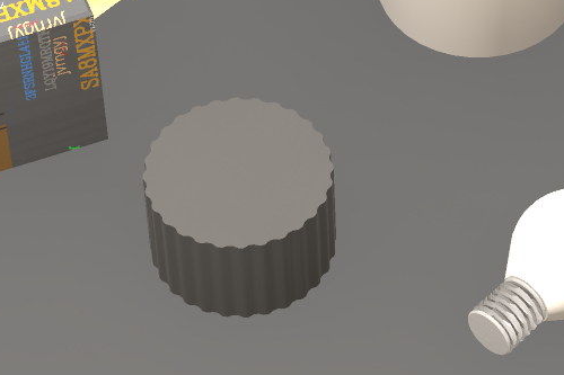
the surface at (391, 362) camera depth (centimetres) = 76.4
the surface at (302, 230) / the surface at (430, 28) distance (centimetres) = 7.4
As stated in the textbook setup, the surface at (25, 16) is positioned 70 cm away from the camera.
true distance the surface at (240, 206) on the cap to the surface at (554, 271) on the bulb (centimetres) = 6.1
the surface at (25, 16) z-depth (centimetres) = 70
